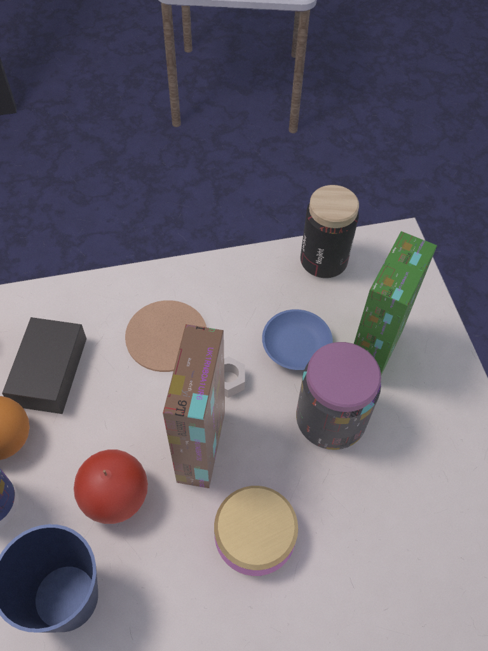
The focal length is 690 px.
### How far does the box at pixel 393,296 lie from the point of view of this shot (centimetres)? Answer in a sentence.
The range from the camera to the box at pixel 393,296 is 67.5 cm.

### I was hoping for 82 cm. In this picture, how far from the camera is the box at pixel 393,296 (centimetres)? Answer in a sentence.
The camera is separated from the box at pixel 393,296 by 67.5 cm.

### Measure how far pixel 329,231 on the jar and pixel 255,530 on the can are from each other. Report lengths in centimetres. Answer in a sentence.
Pixel 329,231 on the jar and pixel 255,530 on the can are 35.2 cm apart.

